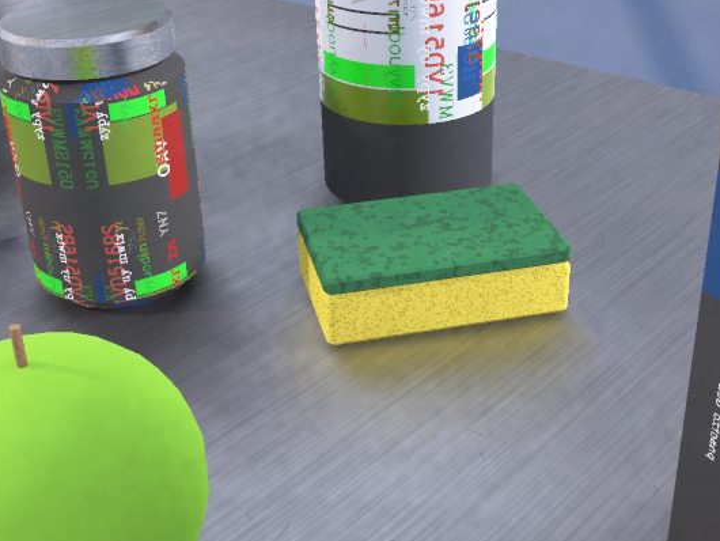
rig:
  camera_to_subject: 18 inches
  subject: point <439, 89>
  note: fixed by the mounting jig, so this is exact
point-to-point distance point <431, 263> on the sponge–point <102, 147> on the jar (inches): 5
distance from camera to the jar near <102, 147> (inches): 15
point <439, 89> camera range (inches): 18
